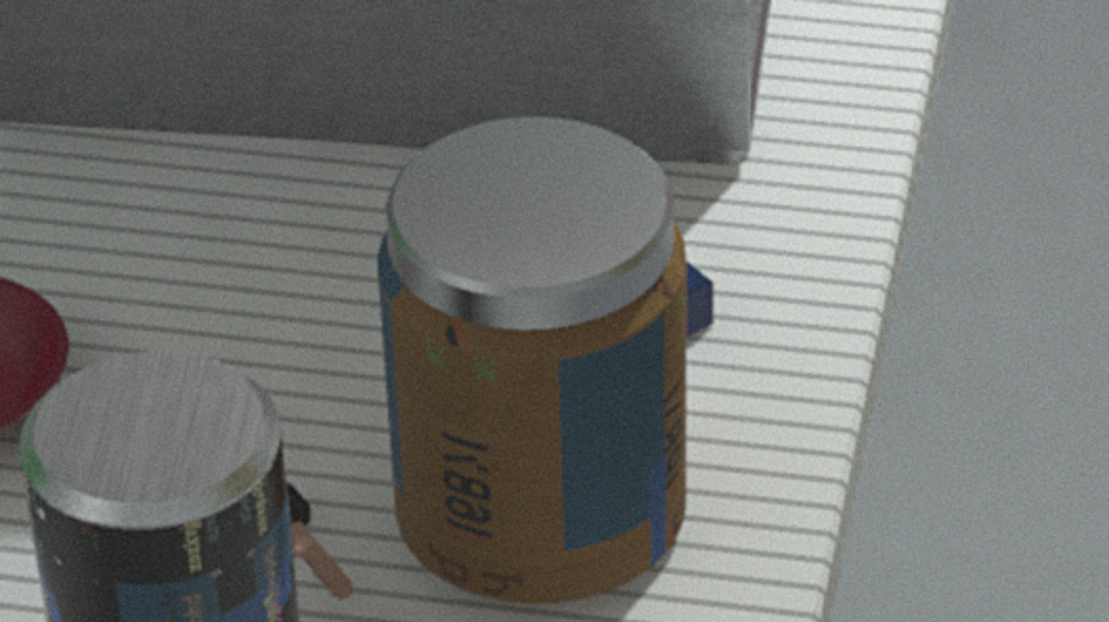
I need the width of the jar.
The jar: about 83 millimeters.
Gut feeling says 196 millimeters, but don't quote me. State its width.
Around 83 millimeters across.
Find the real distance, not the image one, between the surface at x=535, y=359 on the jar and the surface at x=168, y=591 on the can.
The distance is about 125 millimeters.
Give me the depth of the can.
961 millimeters.
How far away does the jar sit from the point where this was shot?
Somewhere near 1022 millimeters.
